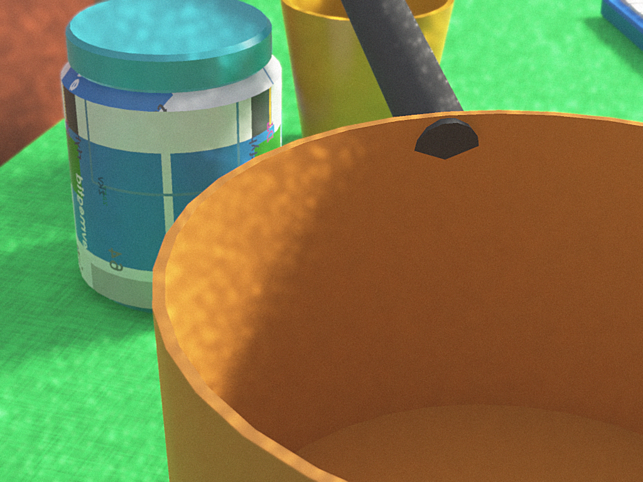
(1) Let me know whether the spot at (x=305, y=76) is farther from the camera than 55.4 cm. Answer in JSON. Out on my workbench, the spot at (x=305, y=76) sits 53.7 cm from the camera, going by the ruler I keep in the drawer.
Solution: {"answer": false}
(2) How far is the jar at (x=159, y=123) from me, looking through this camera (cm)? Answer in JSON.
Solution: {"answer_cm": 40.1}
